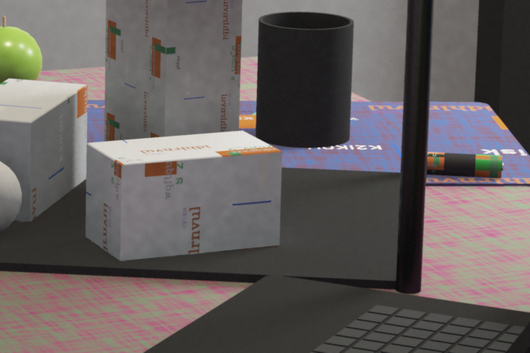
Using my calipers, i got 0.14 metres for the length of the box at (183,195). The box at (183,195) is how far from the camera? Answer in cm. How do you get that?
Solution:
Real size: about 14.0 cm, as given
Opposite edges: (85, 203), (281, 188)
Size in pixels = sqrt((281 - 85)^2 + (203 - 188)^2) = 197 px
Focal length: about 2680 px
Distance from the camera = focal length * real size / size in pixels = 2680 * 14.0 / 197 = 190.5 cm
